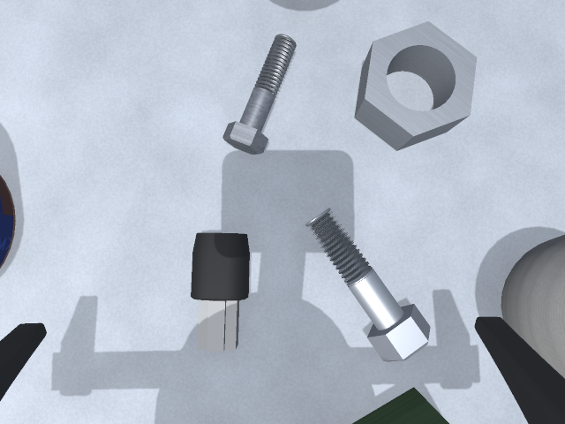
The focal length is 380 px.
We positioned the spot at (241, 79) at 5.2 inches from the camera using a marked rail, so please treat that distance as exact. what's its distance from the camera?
5.2 inches
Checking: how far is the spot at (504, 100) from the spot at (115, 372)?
6.2 inches
